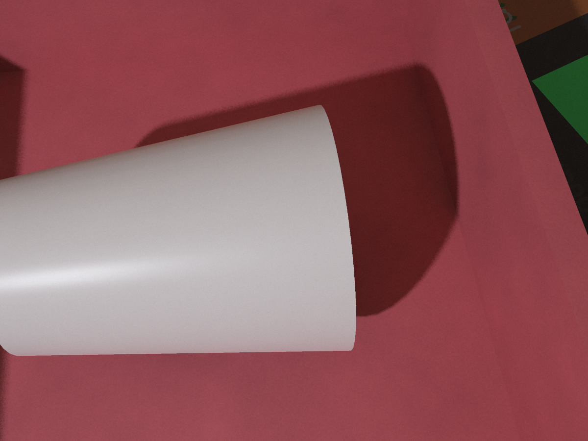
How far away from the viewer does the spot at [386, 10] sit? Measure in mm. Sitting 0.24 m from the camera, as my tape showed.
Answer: 240 mm
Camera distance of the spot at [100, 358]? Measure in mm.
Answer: Around 192 mm
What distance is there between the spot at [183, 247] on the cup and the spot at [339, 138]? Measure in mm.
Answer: Around 99 mm
